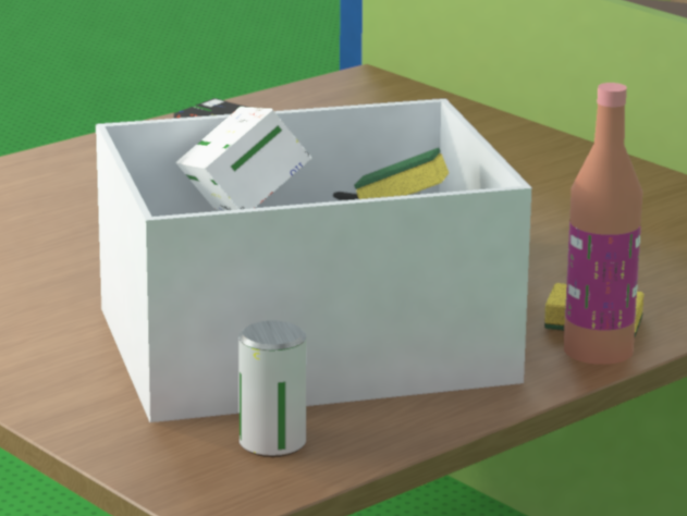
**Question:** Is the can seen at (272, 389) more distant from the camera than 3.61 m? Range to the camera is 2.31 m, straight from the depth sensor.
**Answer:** No

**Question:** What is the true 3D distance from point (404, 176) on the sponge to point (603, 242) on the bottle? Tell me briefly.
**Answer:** It comes to 0.22 m.

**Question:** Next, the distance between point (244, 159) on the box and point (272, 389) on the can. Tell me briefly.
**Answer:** Straight line: 0.28 m.

